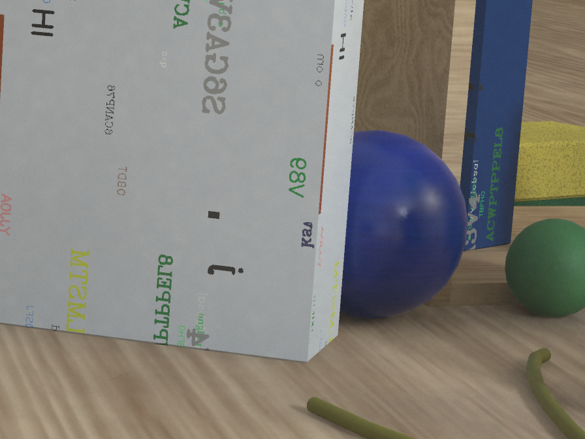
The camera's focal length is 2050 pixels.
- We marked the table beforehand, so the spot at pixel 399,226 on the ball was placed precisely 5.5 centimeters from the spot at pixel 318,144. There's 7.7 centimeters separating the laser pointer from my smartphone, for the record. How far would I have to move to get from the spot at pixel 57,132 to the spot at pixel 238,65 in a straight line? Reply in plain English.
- The distance from the spot at pixel 57,132 to the spot at pixel 238,65 is 5.4 centimeters.
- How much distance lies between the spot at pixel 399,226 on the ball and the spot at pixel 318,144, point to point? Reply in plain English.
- The Euclidean distance from the spot at pixel 399,226 on the ball to the spot at pixel 318,144 measures 5.5 centimeters.
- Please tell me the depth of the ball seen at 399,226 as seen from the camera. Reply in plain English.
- The depth of the ball seen at 399,226 is 58.4 centimeters.
